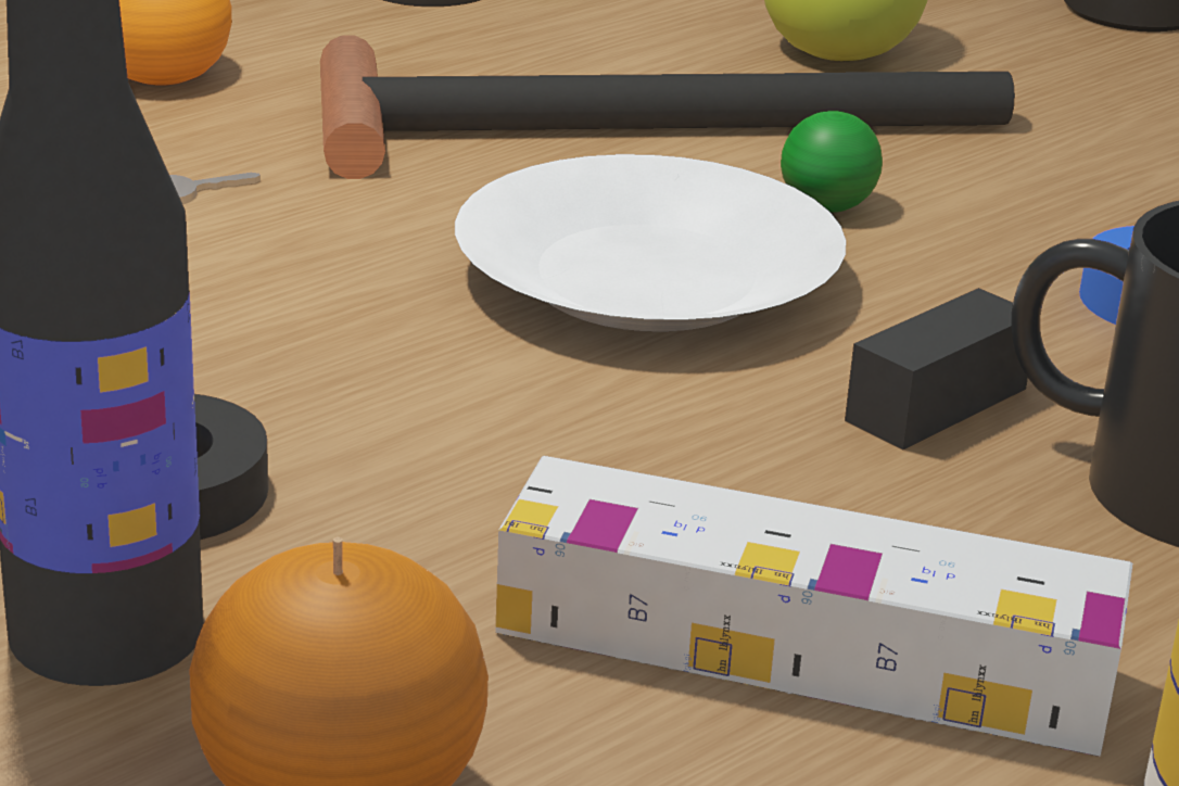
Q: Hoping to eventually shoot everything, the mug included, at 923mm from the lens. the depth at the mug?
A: Approx. 743mm
